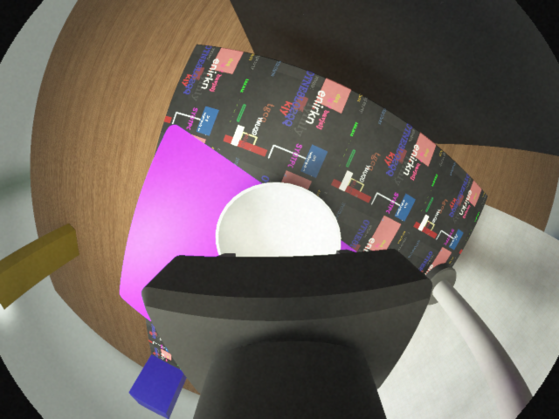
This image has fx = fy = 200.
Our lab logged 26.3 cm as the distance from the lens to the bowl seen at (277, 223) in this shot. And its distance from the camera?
26.3 cm
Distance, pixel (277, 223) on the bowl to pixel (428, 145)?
25.1 cm
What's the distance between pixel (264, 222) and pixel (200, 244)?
11.2 cm
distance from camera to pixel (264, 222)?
26.4 cm
